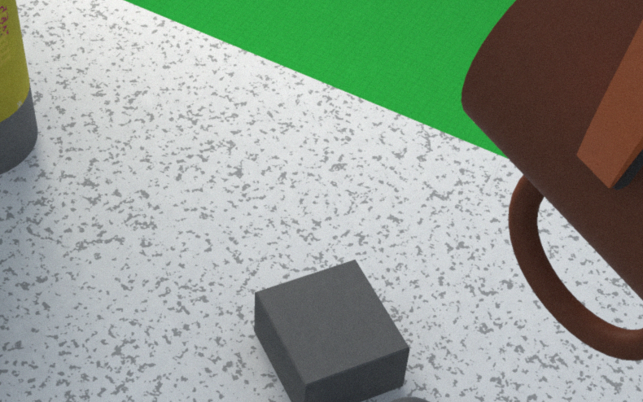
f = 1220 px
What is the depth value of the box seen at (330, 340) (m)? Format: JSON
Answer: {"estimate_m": 0.63}
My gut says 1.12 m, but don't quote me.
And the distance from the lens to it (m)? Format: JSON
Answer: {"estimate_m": 0.63}
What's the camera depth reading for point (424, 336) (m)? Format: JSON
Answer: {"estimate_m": 0.67}
